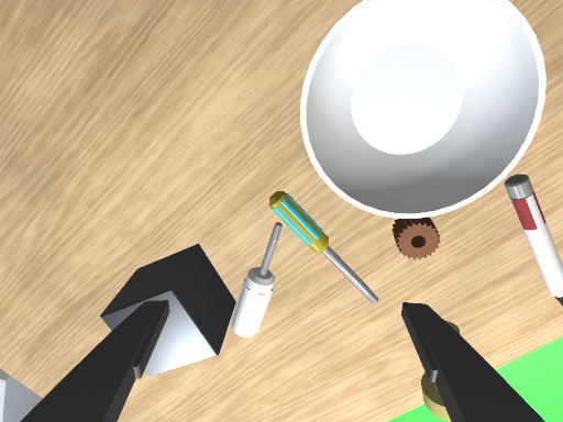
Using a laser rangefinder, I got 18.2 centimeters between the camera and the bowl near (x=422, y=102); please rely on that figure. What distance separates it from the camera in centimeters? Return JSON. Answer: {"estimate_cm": 18.2}
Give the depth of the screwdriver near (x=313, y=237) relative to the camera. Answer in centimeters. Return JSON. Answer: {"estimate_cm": 20.9}
